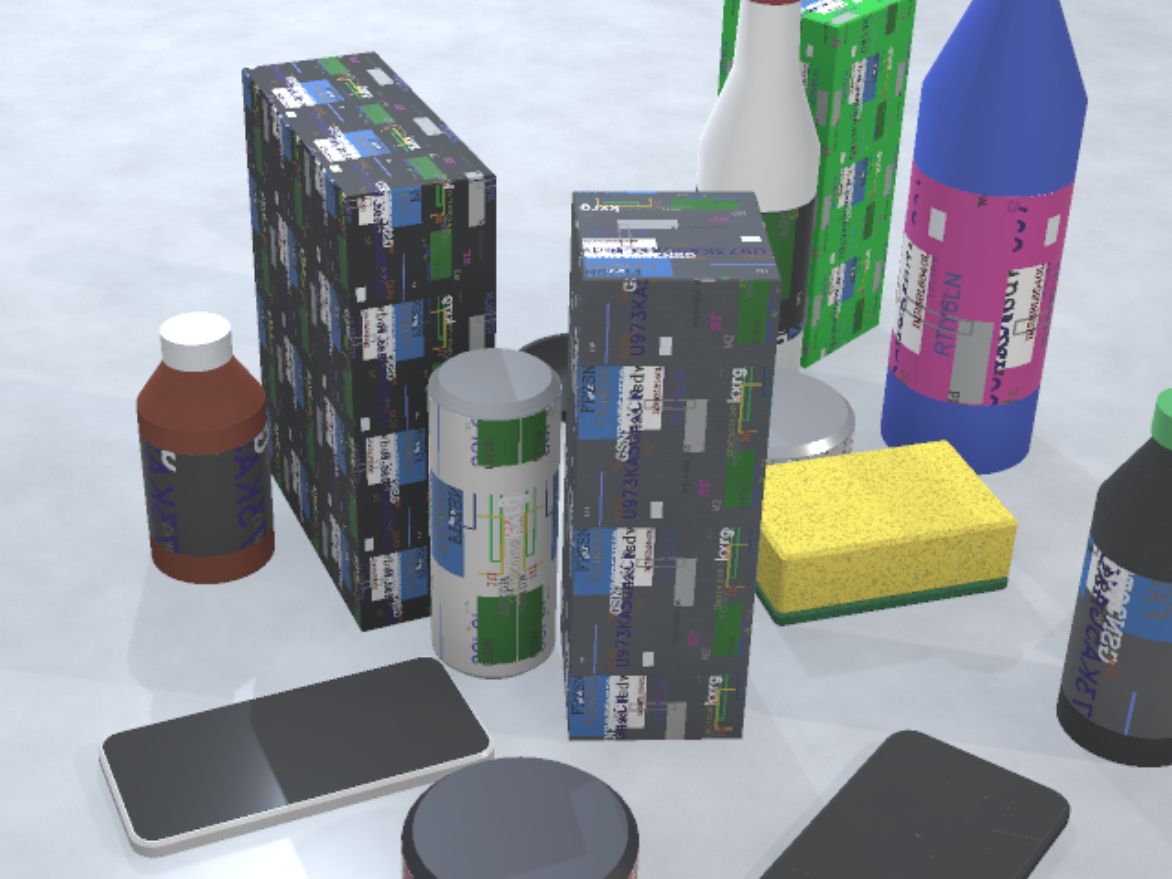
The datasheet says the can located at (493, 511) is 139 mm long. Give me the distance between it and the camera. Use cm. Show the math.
Actual size = 13.9 cm (as stated)
Endpoints: (495, 348), (495, 678)
Apparent size = 678 − 348 = 330 px
Focal length ≈ 2000 px
Depth = focal length × actual size ÷ apparent size = 2000 × 13.9 ÷ 330 = 84.2 cm
